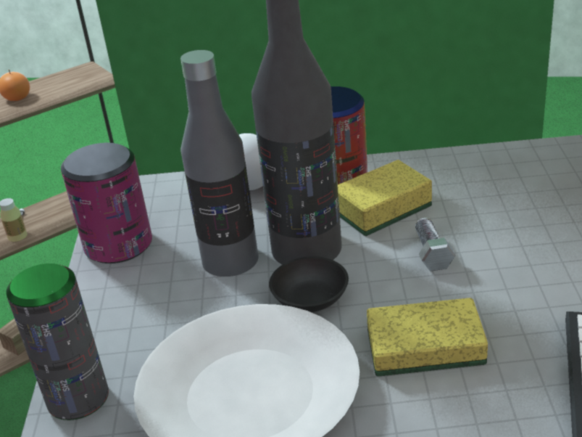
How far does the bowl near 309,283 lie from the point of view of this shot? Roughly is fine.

approximately 87 cm

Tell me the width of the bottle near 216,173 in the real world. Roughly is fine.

approximately 6 cm

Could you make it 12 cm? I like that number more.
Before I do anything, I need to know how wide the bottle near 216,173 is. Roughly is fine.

approximately 6 cm

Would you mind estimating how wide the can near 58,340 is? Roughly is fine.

approximately 5 cm

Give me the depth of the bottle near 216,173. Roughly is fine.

approximately 82 cm

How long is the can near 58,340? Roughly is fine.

approximately 14 cm

